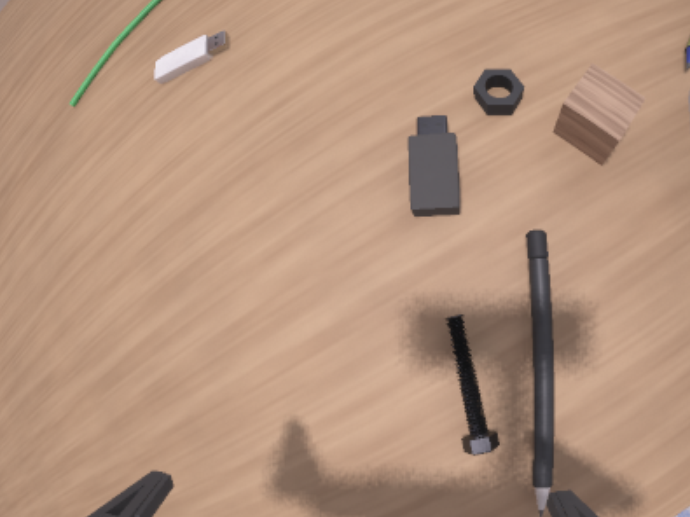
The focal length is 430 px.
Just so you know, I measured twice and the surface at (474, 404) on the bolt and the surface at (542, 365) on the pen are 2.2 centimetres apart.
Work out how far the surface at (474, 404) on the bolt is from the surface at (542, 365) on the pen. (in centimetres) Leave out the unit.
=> 2.2
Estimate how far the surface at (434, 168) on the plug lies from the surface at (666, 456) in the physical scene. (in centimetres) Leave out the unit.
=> 11.5
